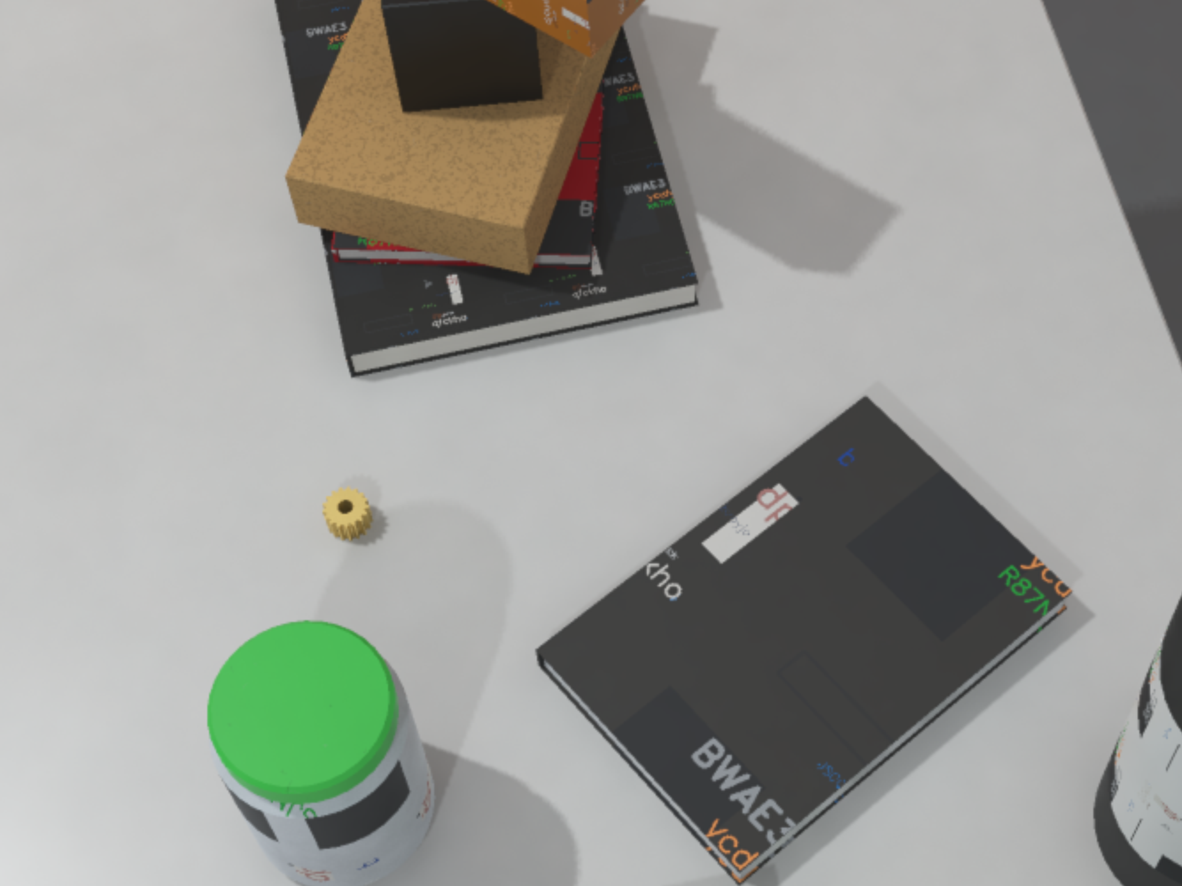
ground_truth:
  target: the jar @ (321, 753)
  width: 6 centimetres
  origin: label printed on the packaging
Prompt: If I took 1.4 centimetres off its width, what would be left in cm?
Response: 4.6

